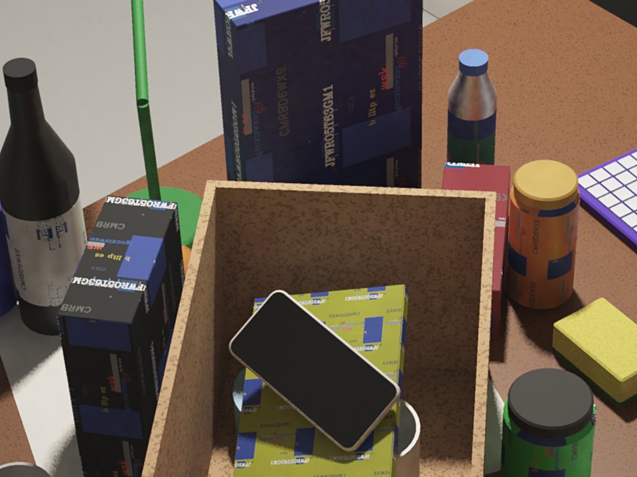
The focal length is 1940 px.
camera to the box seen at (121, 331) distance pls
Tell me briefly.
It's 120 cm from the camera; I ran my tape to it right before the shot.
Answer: 120 cm from the camera.
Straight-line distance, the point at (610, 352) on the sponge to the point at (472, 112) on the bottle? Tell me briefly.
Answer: I get 23 cm.
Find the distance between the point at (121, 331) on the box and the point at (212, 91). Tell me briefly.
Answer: Straight line: 128 cm.
